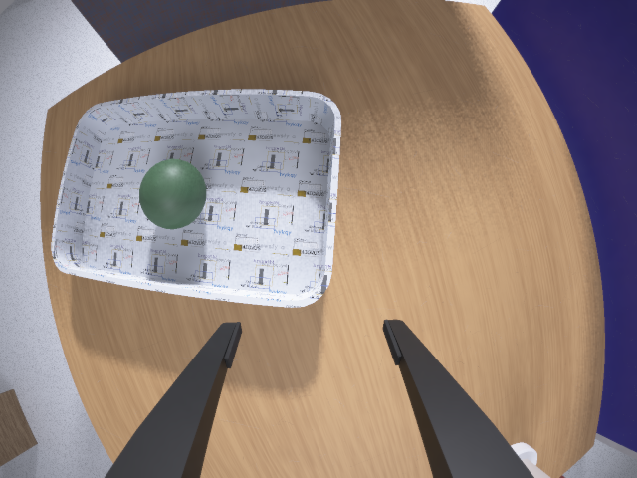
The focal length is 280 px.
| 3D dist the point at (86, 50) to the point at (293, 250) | 2.05 meters |
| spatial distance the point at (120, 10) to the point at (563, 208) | 0.85 meters |
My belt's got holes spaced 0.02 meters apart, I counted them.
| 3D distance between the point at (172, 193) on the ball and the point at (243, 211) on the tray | 0.07 meters |
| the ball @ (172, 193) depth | 0.18 meters |
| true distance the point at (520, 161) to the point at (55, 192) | 0.55 meters |
